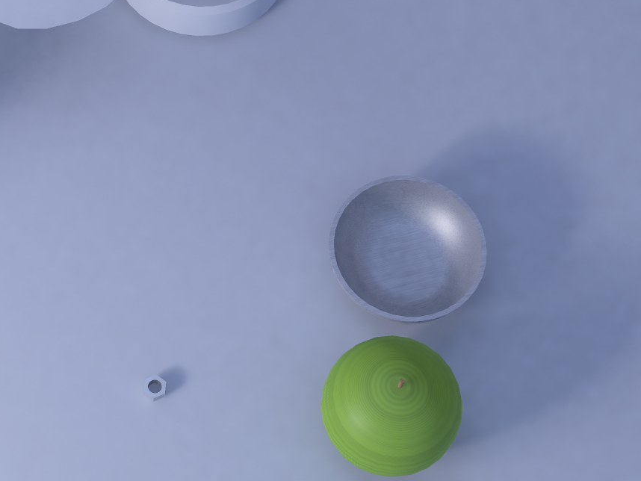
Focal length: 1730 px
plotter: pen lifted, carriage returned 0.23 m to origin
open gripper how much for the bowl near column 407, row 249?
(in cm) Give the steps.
Depth ≈ 105.3 cm
Endpoints: (329, 249), (485, 249)
Span in pixels = 485 - 329 = 156 px
Real span = depth × span in pixels / focal length = 105.3 × 156 / 1730 = 9.5 cm
